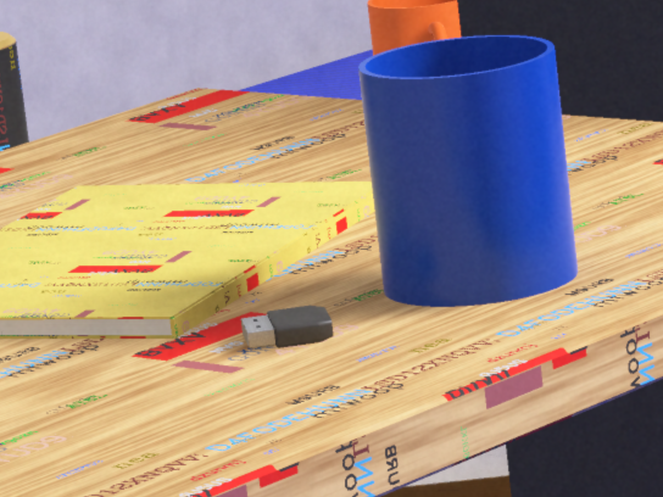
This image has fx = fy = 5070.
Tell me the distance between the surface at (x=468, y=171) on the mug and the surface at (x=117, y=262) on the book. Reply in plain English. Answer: Estimated: 0.21 meters.
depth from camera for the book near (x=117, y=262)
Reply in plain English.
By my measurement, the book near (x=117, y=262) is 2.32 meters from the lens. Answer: Depth: 2.32 meters.
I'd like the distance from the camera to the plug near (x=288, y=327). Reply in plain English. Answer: The camera is 2.17 meters from the plug near (x=288, y=327).
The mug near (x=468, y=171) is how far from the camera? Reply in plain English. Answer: The camera is 2.19 meters from the mug near (x=468, y=171).
